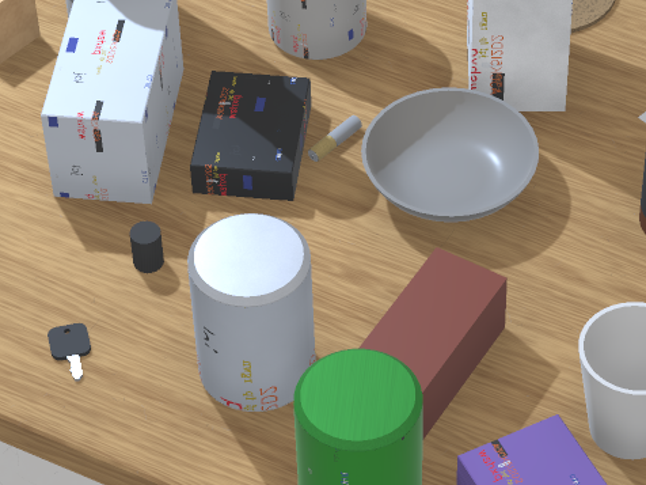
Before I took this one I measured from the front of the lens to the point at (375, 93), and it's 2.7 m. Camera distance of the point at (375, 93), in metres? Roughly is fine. 2.7
